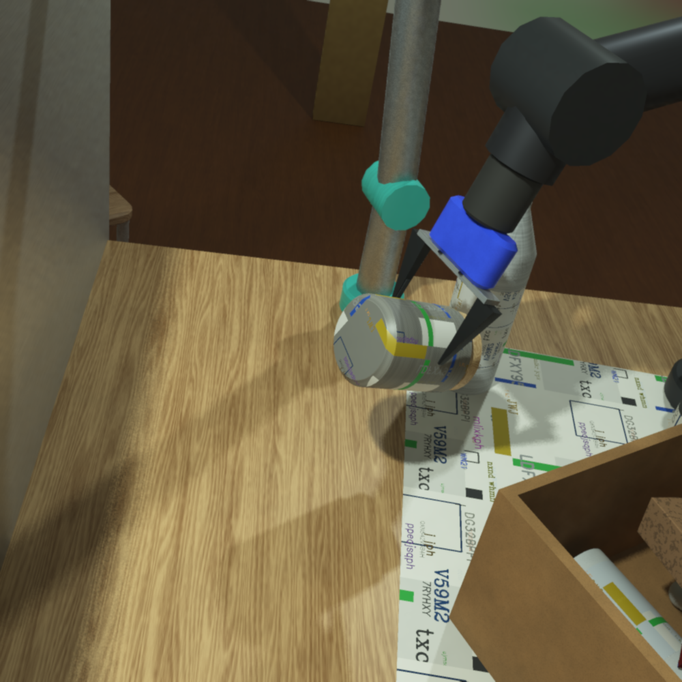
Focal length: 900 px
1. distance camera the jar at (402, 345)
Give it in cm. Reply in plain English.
79.4 cm.
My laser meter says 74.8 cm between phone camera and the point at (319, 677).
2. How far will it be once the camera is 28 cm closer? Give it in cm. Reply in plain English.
It works out to 46.8 cm.
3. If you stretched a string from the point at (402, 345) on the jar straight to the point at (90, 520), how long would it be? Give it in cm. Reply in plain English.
Straight line: 33.3 cm.
